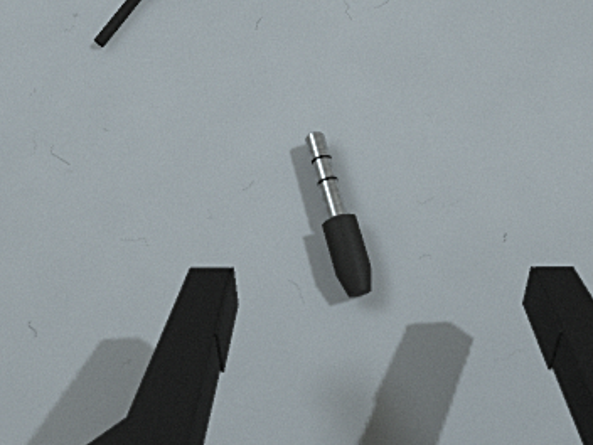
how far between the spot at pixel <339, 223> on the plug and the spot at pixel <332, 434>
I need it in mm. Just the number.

58

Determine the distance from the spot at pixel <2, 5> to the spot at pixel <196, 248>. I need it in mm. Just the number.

130

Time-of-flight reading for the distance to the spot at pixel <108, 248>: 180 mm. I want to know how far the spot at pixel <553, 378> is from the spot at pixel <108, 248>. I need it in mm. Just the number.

130

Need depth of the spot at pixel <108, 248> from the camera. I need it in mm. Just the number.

180

